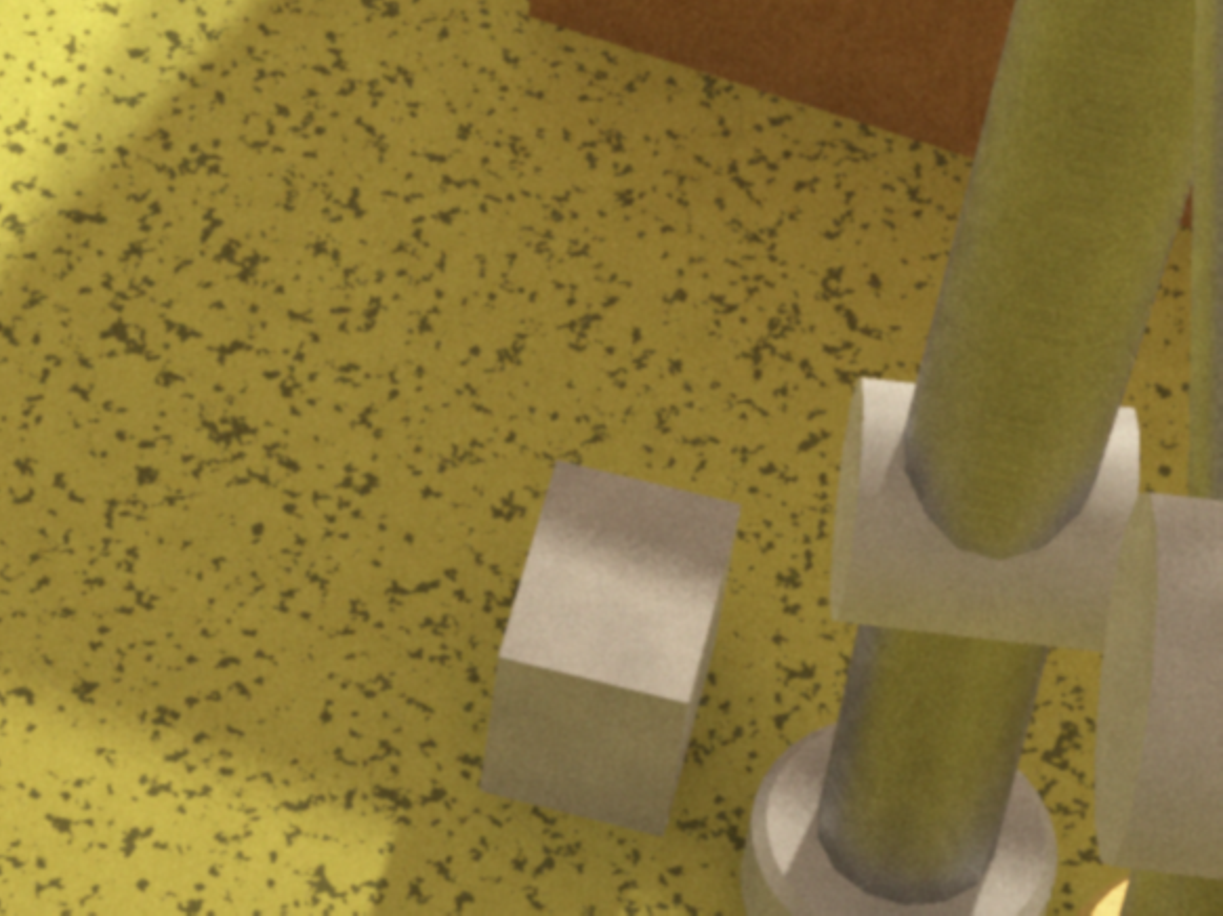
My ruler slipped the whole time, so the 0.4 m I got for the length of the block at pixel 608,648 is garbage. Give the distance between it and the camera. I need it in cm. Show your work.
Physical size ≈ 10.2 cm
Endpoints: (566, 812), (648, 482)
Apparent size = √((648 - 566)² + (812 - 482)²) = 340 px
Focal length ≈ 5670 px
Depth = focal length × physical size / apparent size = 5670 × 10.2 / 340 = 170.1 cm
